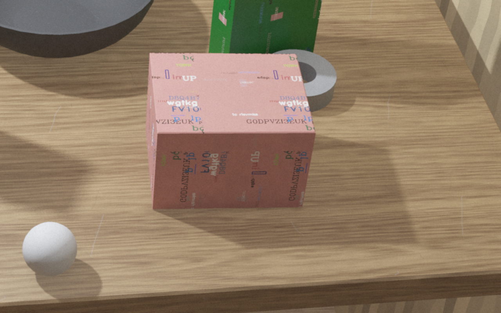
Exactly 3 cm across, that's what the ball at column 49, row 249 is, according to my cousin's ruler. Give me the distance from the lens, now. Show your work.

Physical size = 3.0 cm, as given
Edge pixels: (22, 249), (76, 249)
Apparent size = 76 - 22 = 54 px
Focal length: about 1160 px
Distance from the camera = focal length * physical size / apparent size = 1160 * 3.0 / 54 = 64.4 cm
